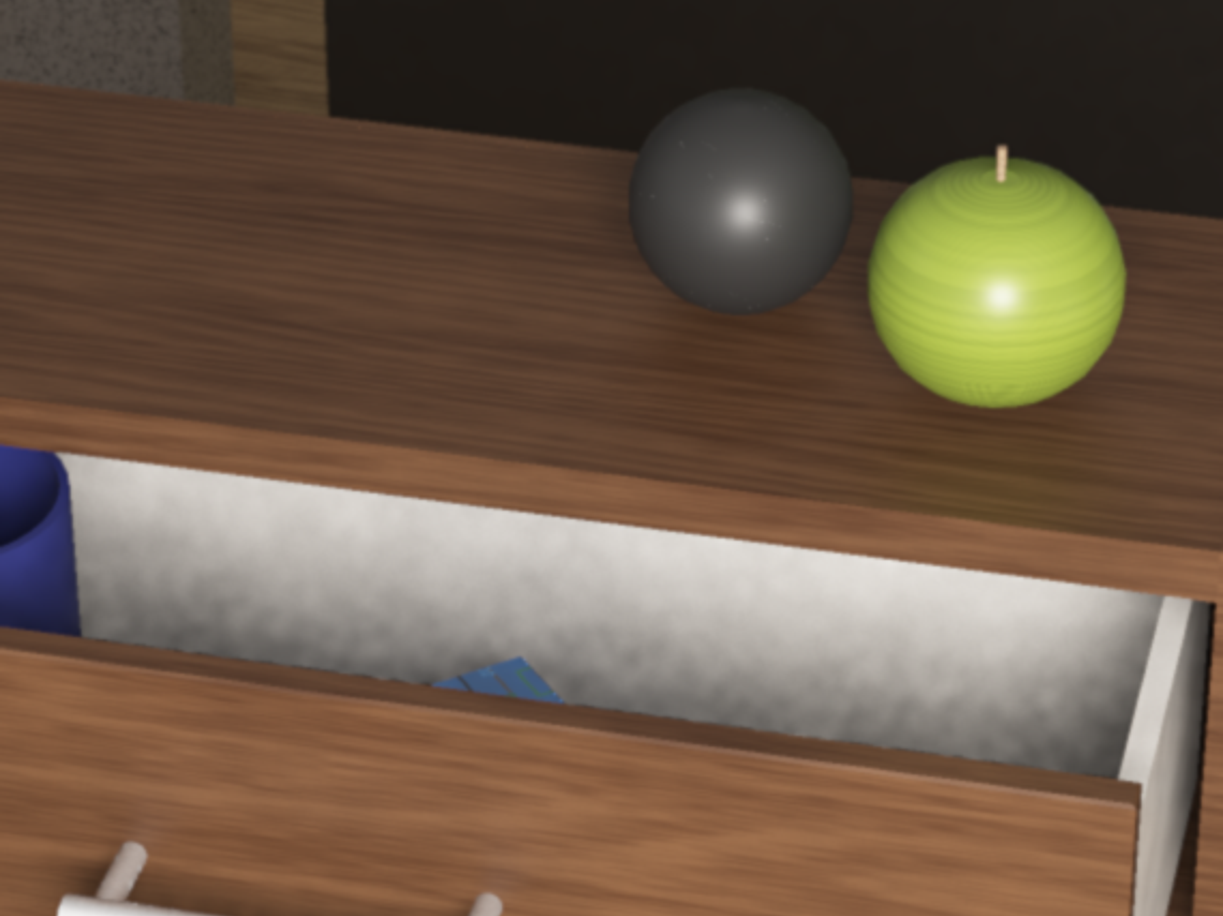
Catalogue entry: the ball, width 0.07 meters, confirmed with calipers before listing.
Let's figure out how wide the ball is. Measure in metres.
0.07 meters
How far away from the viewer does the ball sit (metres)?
About 1.51 meters
